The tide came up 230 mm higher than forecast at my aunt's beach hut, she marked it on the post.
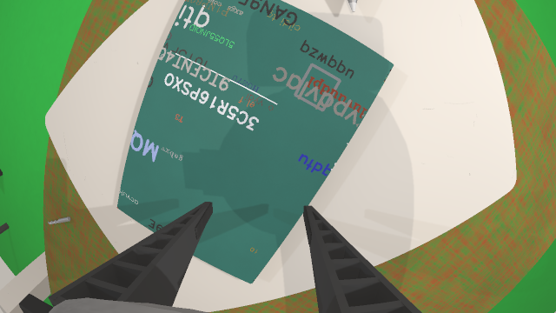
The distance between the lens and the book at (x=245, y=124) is 140 mm.
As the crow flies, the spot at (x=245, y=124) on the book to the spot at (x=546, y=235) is 347 mm.
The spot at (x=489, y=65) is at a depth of 120 mm.
